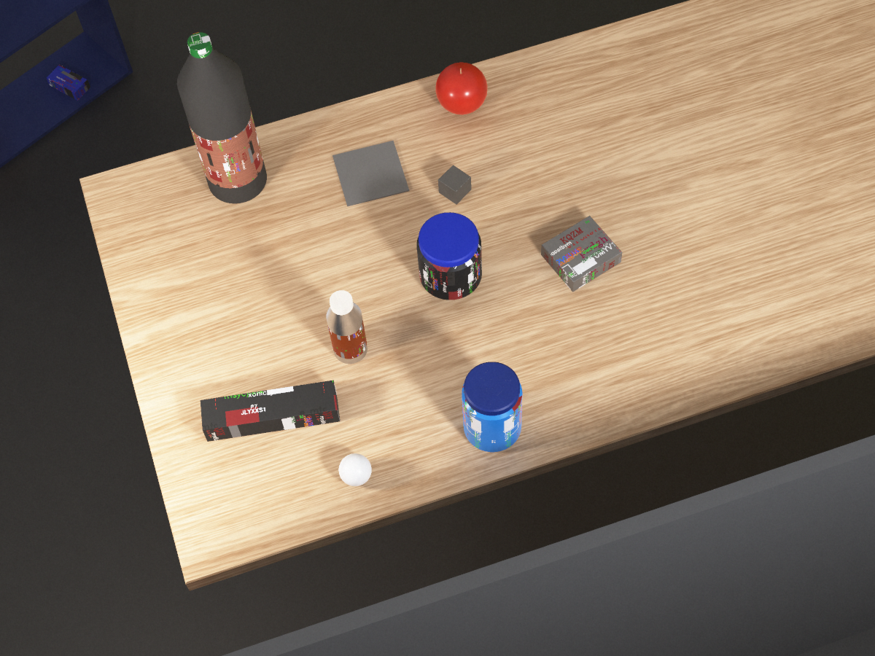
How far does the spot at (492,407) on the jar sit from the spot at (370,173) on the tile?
0.49 m
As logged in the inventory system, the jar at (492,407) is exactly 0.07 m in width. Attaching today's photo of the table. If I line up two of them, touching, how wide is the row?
0.14 m
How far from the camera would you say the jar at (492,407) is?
1.68 m
